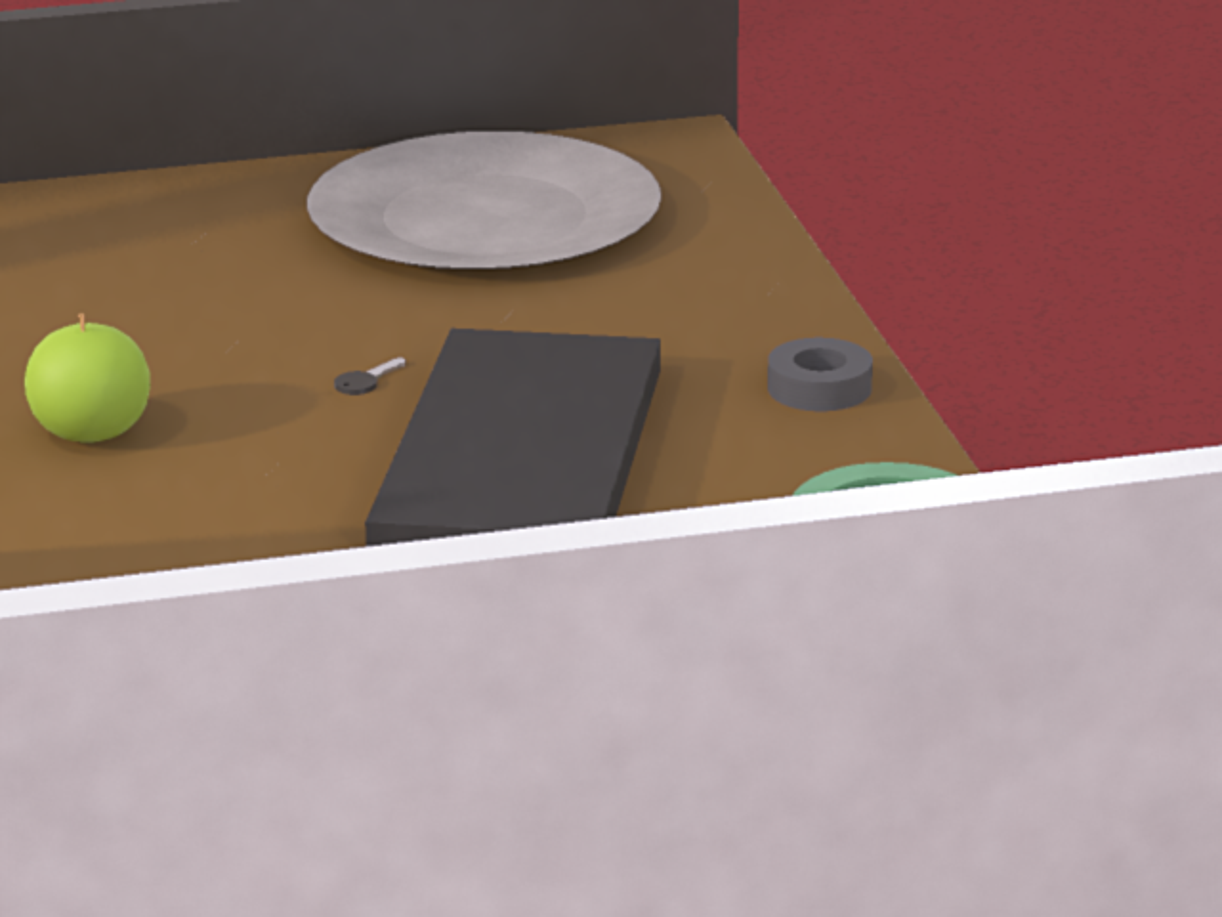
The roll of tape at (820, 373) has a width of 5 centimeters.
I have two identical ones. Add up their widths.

10 centimeters.

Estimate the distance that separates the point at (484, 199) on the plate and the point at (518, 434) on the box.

32 centimeters.

